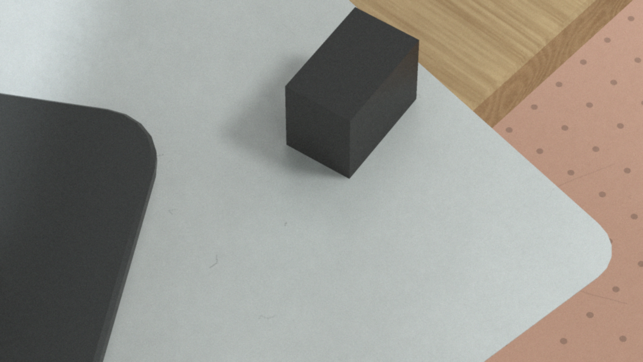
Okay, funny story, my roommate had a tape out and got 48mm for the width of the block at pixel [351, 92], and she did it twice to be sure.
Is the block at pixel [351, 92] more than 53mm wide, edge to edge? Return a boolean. False
